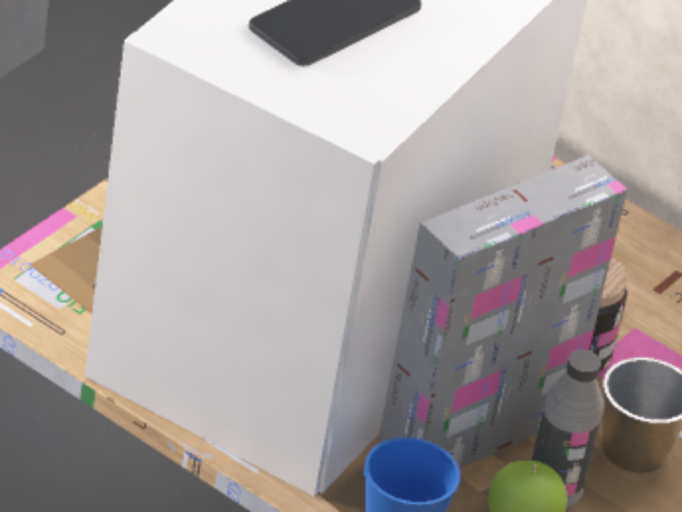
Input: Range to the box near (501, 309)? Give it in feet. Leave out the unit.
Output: 10.9
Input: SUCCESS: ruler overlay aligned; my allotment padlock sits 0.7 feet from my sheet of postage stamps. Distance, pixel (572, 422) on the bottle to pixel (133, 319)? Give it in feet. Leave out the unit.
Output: 1.4
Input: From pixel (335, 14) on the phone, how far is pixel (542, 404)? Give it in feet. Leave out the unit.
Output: 1.5
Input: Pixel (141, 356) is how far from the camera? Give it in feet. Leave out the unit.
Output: 11.2
